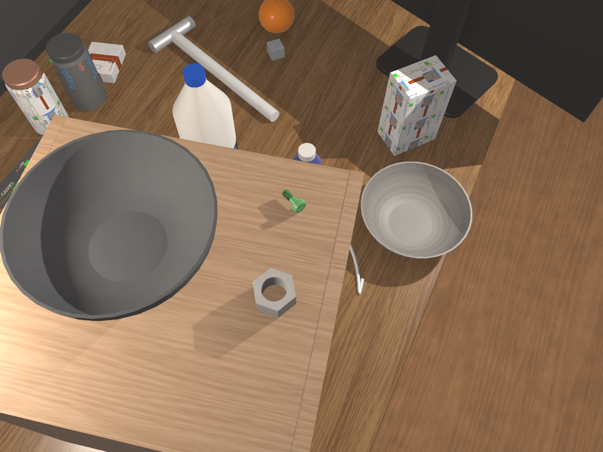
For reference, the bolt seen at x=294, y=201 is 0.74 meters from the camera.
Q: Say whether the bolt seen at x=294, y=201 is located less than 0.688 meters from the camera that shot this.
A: no
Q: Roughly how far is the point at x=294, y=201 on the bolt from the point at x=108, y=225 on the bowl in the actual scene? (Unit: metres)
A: 0.247
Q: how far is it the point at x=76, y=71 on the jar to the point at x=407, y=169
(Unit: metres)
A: 0.806
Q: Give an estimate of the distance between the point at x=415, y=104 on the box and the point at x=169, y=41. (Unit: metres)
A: 0.723
